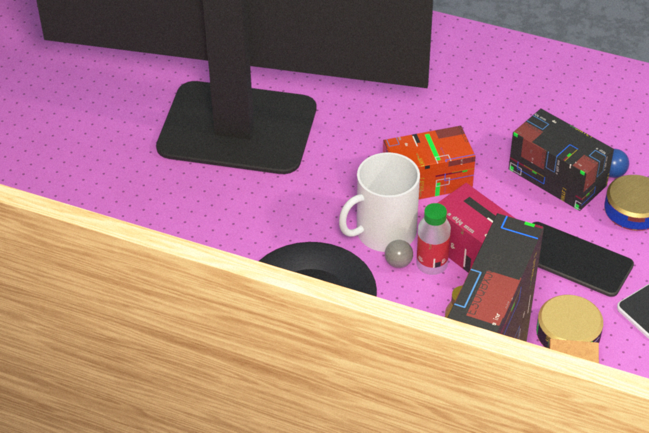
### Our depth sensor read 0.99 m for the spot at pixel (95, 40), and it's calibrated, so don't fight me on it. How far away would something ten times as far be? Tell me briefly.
Going by the figure you gave, it's 9.9 m.

